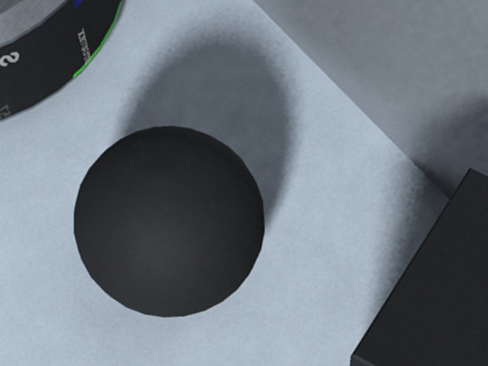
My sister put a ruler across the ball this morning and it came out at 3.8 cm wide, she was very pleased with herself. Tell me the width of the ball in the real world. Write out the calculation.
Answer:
Real size: about 3.8 cm (as stated)
No estimate is needed, so the answer is 3.8 cm.
